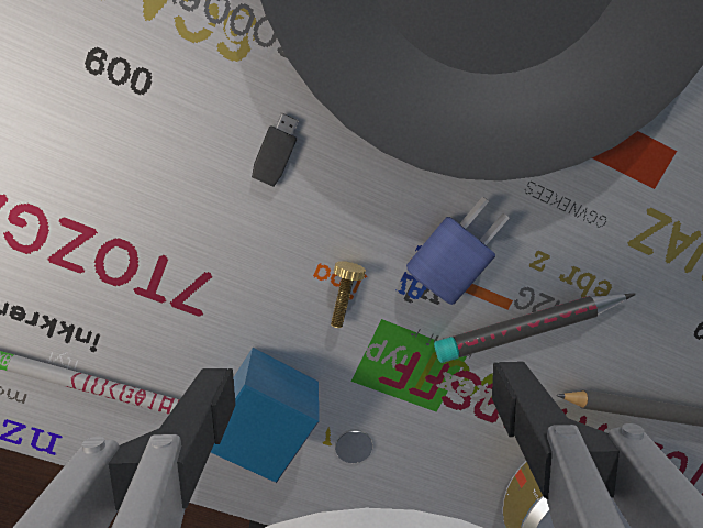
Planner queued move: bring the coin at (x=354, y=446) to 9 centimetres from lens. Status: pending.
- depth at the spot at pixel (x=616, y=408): 29 centimetres.
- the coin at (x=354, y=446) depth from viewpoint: 30 centimetres.
